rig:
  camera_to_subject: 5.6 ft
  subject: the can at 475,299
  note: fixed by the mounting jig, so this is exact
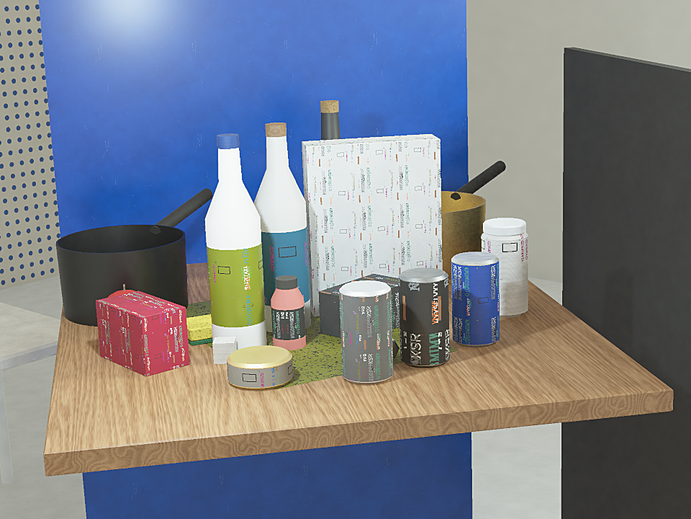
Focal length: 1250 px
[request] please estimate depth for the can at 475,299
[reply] According to the information above, 5.6 ft.
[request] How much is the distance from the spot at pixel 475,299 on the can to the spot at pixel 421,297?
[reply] I get 0.4 ft.
